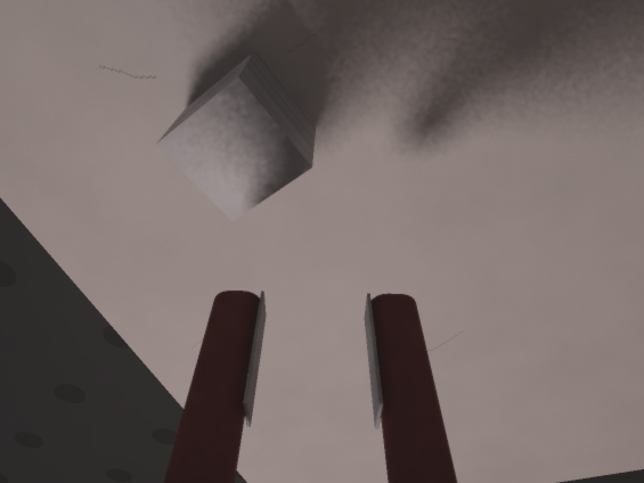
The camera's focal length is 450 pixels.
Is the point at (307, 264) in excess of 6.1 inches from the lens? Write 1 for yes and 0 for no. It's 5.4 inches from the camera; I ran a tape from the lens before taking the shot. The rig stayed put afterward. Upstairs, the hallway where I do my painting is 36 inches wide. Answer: 0
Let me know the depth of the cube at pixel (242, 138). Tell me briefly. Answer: It's 3.6 inches away.
